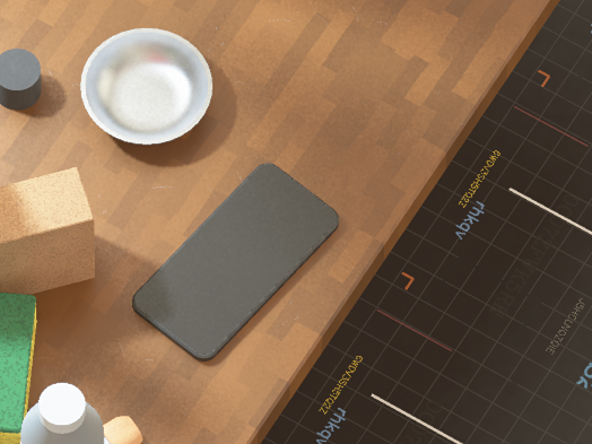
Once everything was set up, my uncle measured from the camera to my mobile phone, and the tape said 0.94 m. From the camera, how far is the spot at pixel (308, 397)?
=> 5.09 m.
